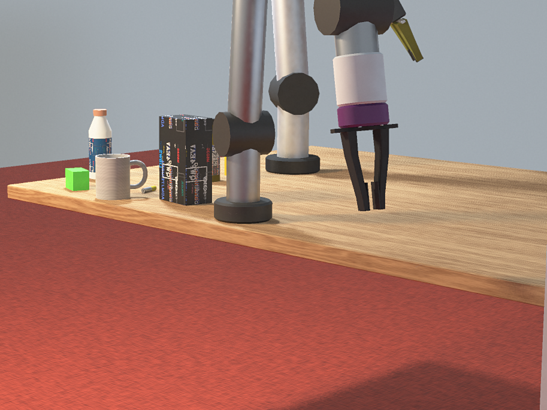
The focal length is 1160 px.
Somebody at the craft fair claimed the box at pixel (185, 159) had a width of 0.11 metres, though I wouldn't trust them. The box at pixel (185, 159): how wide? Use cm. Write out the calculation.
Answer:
Distance from the camera ≈ 229.9 cm
Opposite edges: (159, 160), (211, 160)
Span in the image = 211 - 159 = 52 px
True span = distance from the camera × span in the image / focal length = 229.9 × 52 / 1160 = 10.3 cm
